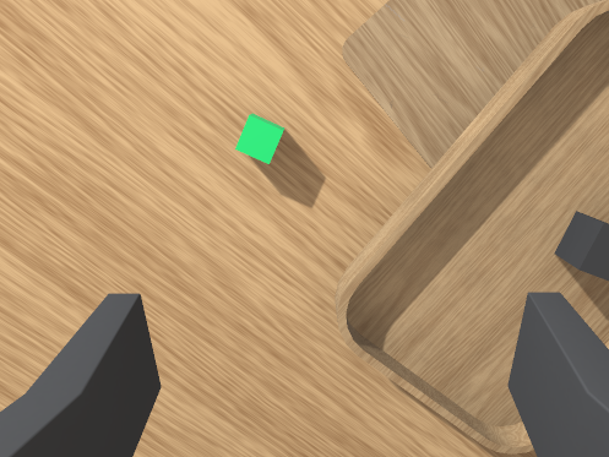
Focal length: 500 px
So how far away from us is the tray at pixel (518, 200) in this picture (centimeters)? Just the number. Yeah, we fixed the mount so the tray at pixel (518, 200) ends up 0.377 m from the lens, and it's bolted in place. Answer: 37.7
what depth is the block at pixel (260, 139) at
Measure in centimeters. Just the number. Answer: 34.6
